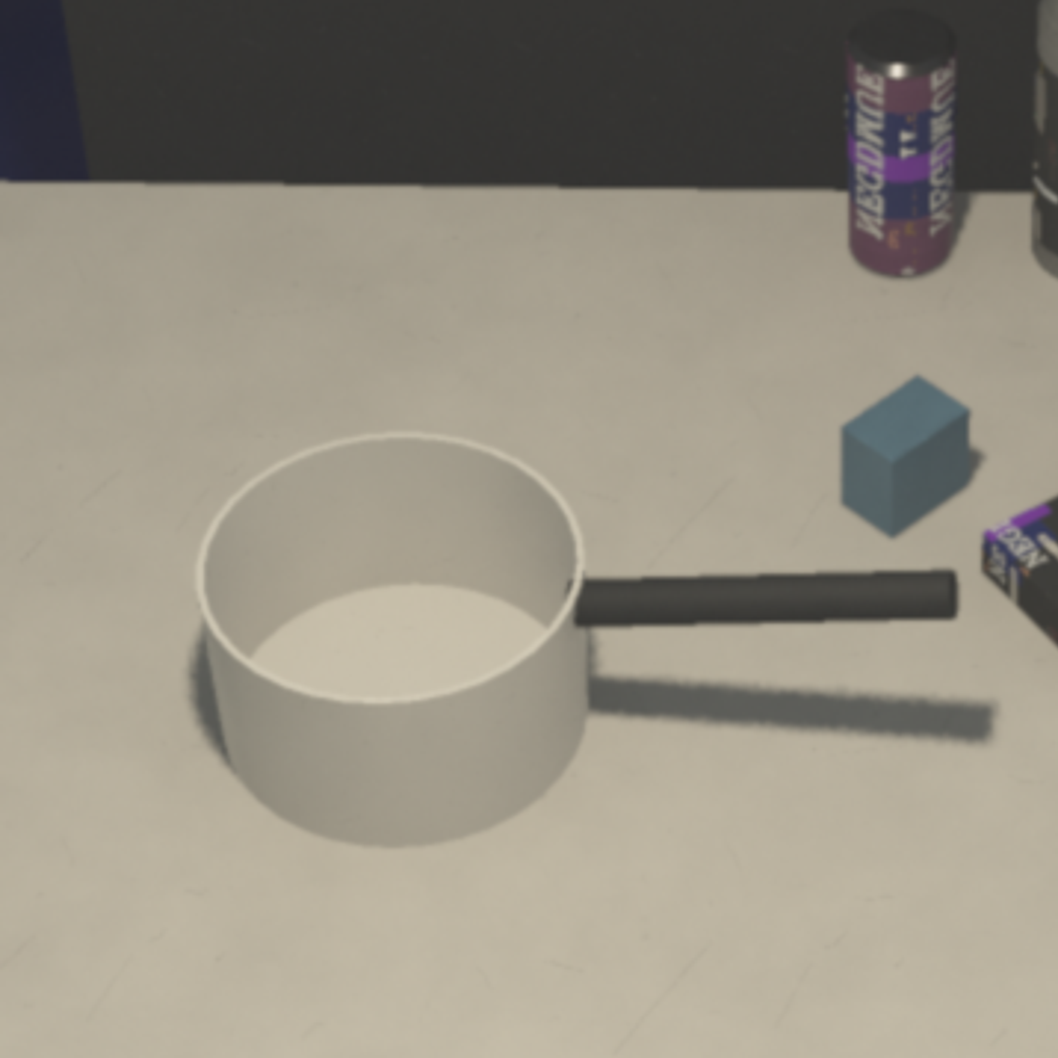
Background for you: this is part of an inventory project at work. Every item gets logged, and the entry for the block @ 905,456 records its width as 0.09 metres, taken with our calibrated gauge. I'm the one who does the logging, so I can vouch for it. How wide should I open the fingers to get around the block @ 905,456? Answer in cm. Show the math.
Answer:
Real size ~ 9.0 cm (your figure)
There's nothing to calculate: the width is 9.0 cm.
